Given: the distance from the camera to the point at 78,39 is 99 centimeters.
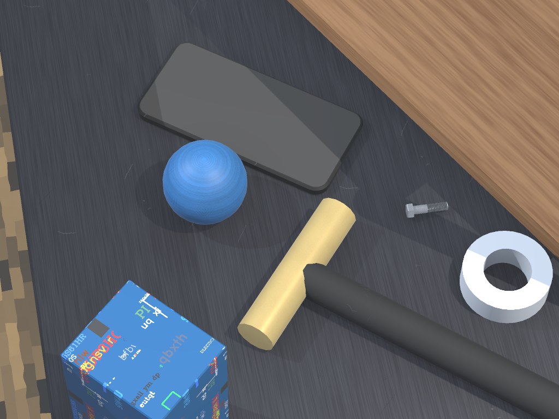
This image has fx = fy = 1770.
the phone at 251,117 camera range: 96 centimeters
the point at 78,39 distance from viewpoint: 99 centimeters
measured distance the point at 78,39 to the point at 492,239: 26 centimeters
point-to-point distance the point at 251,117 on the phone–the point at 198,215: 8 centimeters
